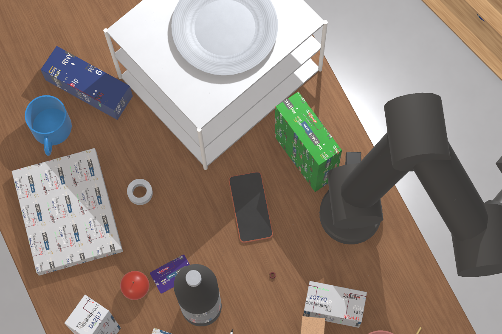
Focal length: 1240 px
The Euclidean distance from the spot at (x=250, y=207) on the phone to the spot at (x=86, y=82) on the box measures 0.5 meters.
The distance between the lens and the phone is 2.7 meters.
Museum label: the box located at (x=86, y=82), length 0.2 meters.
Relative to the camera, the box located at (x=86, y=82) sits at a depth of 2.7 meters.
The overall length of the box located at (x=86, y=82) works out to 0.2 meters.
